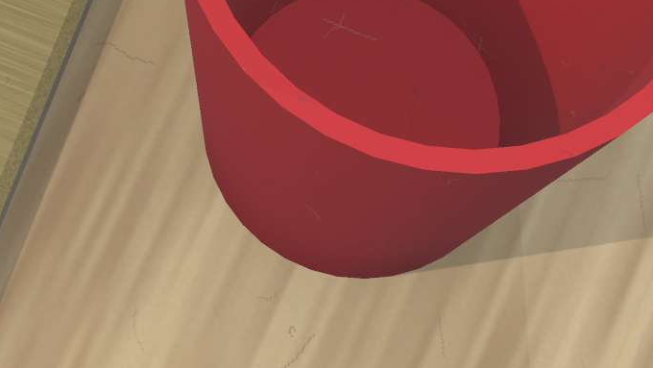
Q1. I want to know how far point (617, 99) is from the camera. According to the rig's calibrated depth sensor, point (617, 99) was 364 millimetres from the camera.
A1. 364 millimetres

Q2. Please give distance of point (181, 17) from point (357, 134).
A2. 122 millimetres

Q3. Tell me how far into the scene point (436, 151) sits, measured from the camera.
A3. 336 millimetres

